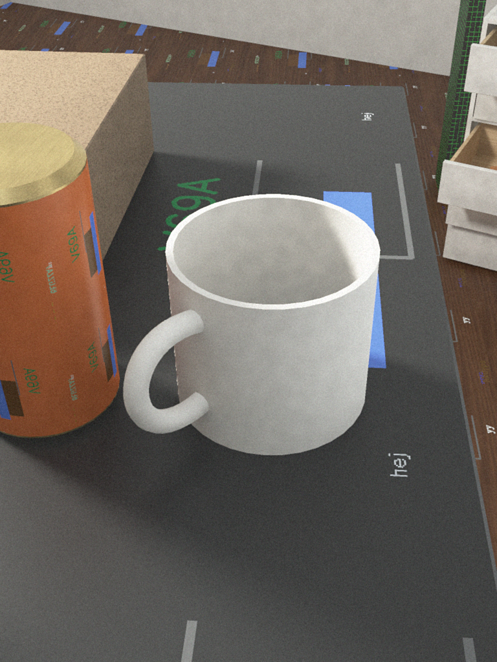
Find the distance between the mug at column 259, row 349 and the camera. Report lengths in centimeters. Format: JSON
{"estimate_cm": 31.2}
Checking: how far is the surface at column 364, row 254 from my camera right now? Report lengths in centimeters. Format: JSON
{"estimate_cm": 34.9}
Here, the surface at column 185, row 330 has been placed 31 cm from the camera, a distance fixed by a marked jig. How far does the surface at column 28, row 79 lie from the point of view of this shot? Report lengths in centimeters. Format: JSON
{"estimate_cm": 50.5}
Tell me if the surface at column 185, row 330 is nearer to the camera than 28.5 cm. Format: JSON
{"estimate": false}
